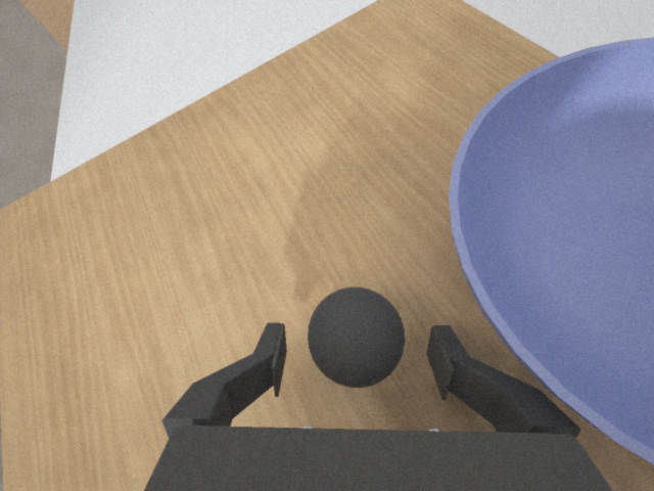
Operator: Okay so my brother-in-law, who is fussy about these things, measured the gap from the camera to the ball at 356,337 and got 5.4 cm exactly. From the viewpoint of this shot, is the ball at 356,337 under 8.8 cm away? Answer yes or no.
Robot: Yes.
